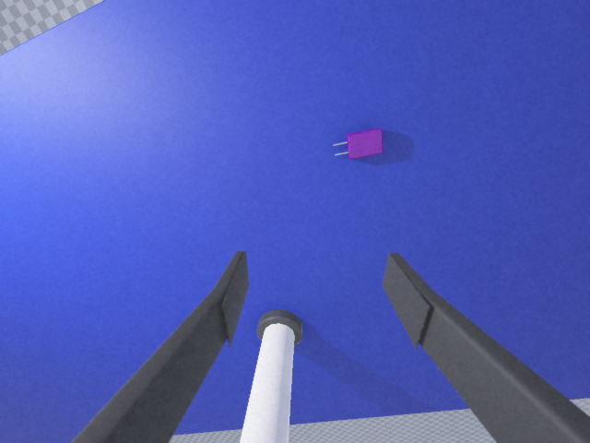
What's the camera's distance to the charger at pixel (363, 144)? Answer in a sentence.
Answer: It's about 28cm away.
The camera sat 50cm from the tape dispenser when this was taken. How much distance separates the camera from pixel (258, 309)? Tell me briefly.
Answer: Approximately 43cm.
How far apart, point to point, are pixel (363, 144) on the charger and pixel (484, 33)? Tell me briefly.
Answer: Roughly 17cm.
